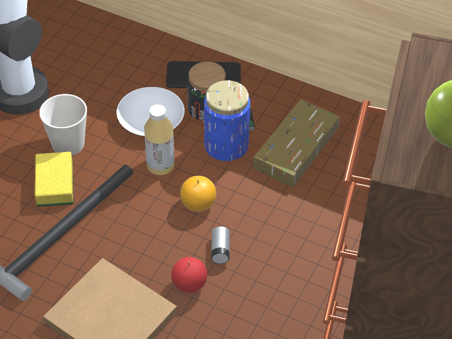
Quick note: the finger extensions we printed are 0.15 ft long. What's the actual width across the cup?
0.3 ft
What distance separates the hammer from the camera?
6.5 ft
